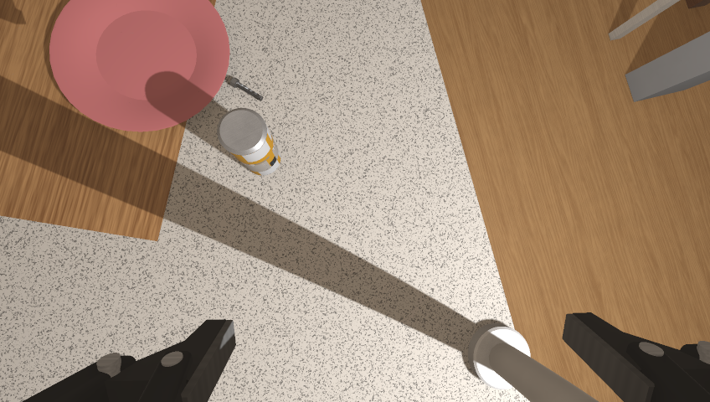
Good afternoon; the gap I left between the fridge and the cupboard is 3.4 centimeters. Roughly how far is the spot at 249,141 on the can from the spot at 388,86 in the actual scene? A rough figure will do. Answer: 26 centimeters
